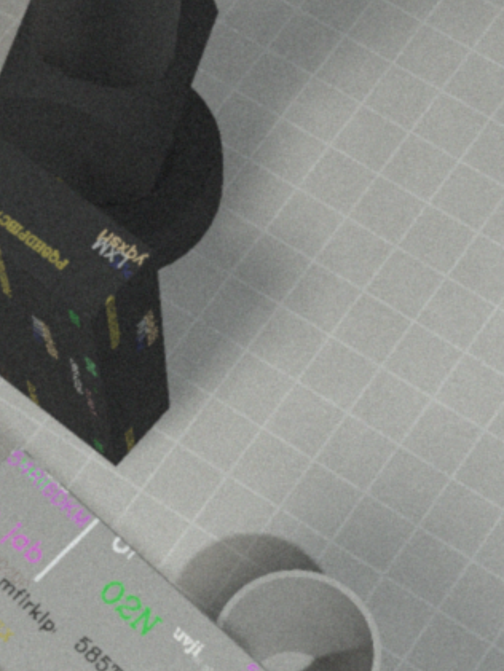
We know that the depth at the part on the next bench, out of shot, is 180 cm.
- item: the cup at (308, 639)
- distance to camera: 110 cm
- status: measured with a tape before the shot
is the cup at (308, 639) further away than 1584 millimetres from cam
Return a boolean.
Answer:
false
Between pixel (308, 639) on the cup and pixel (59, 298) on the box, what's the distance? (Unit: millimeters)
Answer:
259 millimetres
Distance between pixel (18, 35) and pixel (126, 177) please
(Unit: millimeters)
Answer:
102 millimetres
